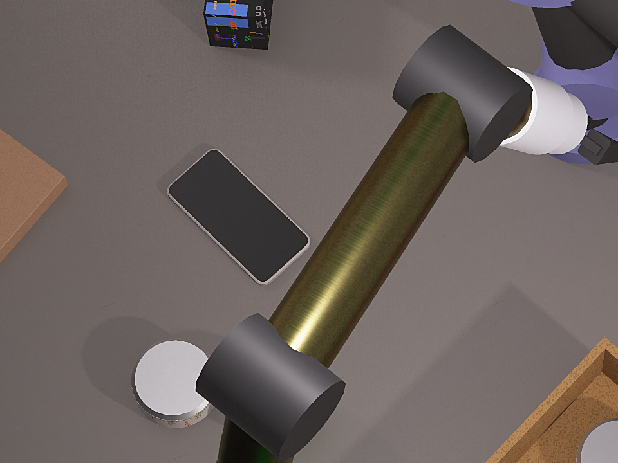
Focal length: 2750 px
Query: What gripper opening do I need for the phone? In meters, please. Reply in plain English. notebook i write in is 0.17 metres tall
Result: It measures about 0.07 metres.
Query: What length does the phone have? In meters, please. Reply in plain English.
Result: About 0.15 metres, I think.
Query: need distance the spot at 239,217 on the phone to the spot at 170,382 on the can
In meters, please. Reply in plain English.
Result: 0.2 metres
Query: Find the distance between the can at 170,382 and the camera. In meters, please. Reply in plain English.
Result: 2.7 metres.
